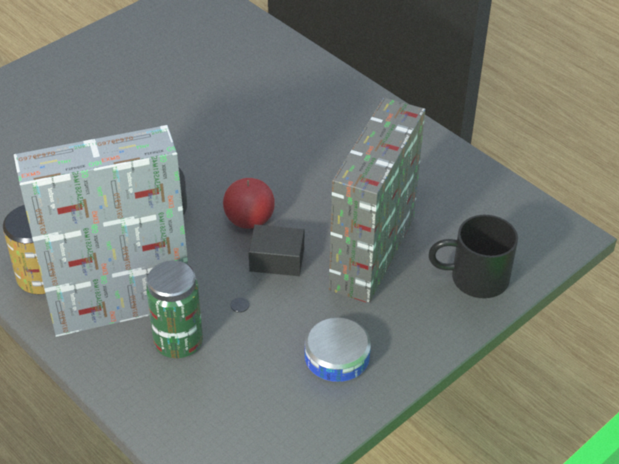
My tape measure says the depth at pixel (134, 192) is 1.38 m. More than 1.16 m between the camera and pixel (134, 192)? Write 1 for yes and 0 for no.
1
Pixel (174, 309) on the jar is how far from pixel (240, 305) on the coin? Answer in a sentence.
A string stretched from pixel (240, 305) on the coin to pixel (174, 309) on the jar would measure 0.16 m.
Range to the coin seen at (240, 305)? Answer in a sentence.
The camera is separated from the coin seen at (240, 305) by 1.56 m.
